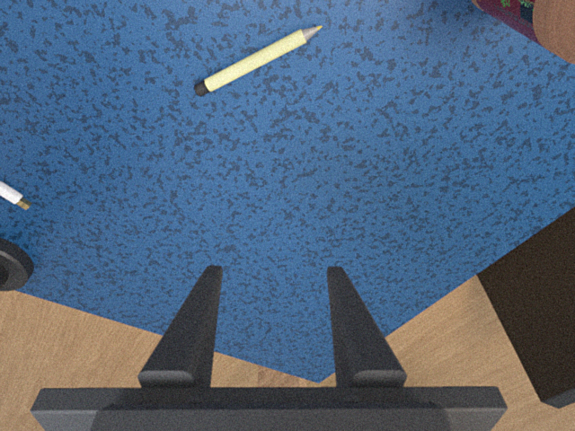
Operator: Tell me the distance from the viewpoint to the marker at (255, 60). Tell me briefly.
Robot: The marker at (255, 60) sits 0.328 m from the camera.
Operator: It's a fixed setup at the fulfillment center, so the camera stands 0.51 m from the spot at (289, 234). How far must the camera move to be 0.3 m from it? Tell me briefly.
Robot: That would be 0.21 m.
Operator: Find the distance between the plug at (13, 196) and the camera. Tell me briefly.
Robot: The plug at (13, 196) has a depth from the camera of 0.45 m.
